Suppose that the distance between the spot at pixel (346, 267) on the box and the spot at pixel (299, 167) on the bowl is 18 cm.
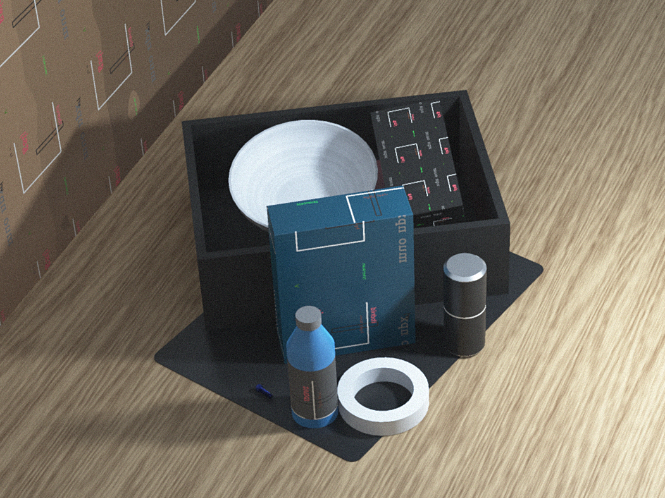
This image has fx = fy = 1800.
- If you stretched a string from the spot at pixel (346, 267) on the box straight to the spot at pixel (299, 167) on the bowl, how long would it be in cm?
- 18 cm
